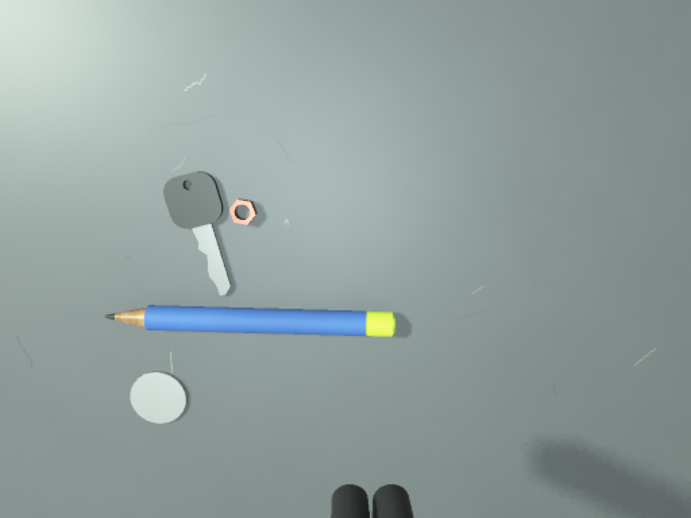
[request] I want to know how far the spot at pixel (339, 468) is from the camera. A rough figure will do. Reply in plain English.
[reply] Approximately 9 inches.
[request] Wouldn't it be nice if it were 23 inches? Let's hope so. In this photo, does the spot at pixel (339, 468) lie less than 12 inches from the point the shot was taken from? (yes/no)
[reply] yes
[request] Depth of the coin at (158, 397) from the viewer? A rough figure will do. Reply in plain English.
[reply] 9 inches or so.
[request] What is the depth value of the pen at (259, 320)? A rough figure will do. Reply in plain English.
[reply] That's 8 inches.
